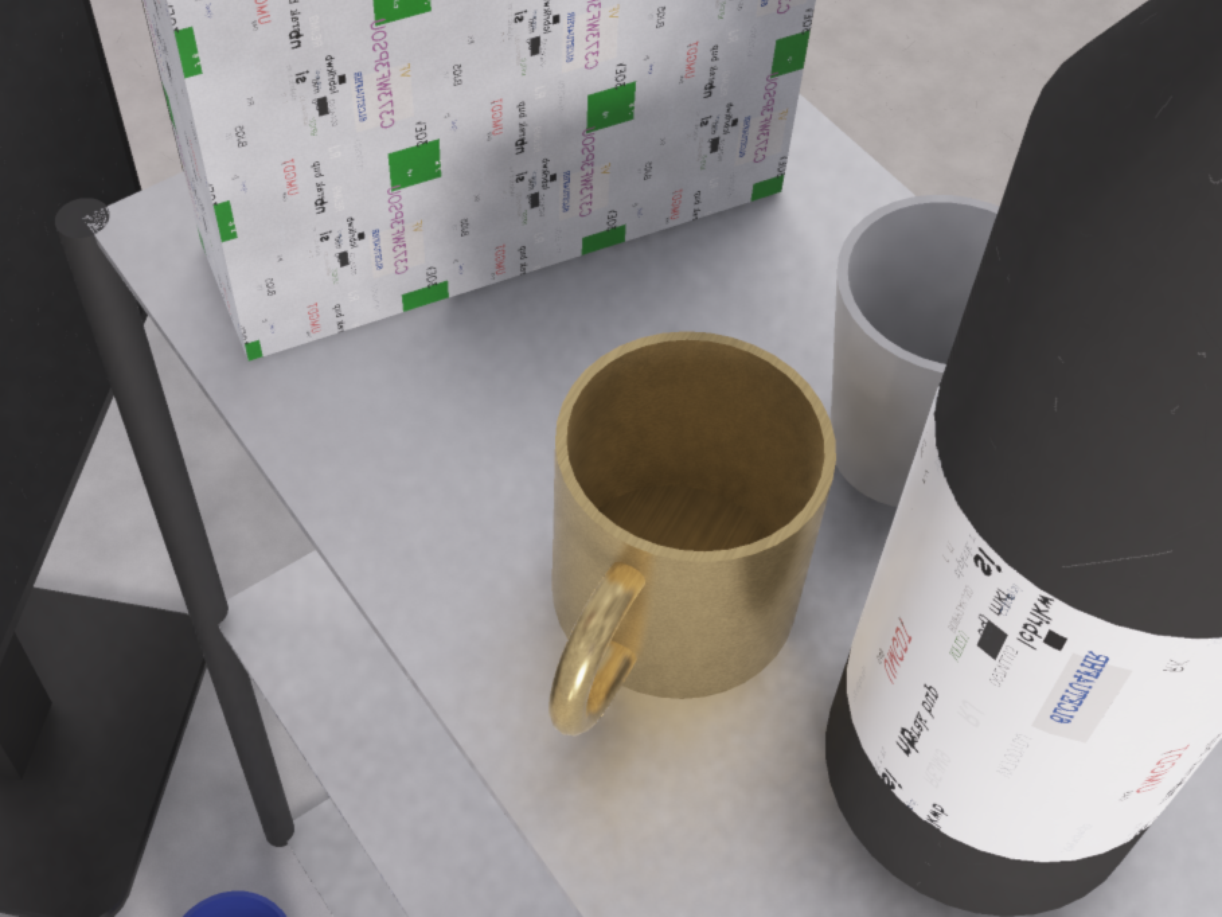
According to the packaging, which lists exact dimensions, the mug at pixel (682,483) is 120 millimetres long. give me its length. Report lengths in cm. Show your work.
Actual size = 12.0 cm, as given
There's nothing to calculate: the length is 12.0 cm.
